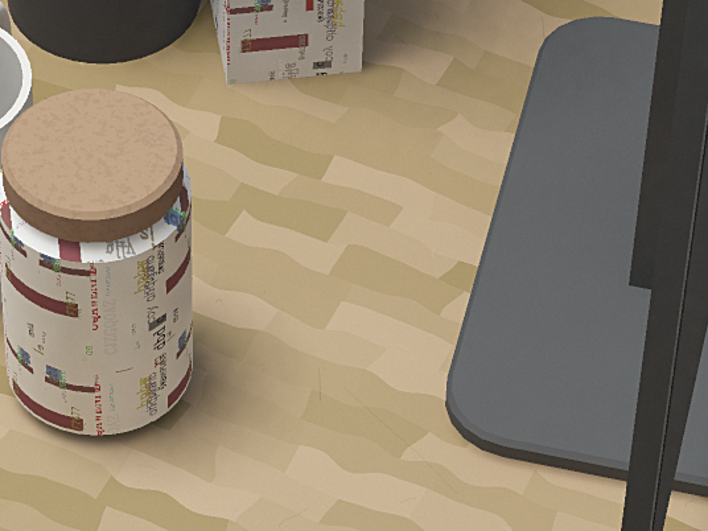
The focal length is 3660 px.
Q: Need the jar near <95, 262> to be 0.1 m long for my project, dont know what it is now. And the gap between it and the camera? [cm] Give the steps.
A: Actual size ≈ 12.4 cm
Opposite edges: (92, 89), (96, 433)
Size in the image = √((96 - 92)² + (433 - 89)²) = 344 px
Depth = focal length × actual size / size in the image = 3660 × 12.4 / 344 = 131.9 cm
